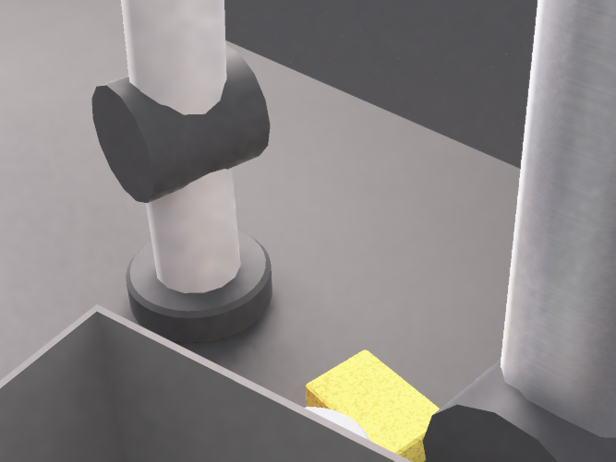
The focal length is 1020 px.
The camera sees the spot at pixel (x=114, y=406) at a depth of 58 cm.
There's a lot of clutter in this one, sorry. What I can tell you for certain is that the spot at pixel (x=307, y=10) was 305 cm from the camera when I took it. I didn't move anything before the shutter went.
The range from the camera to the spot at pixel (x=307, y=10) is 305 cm.
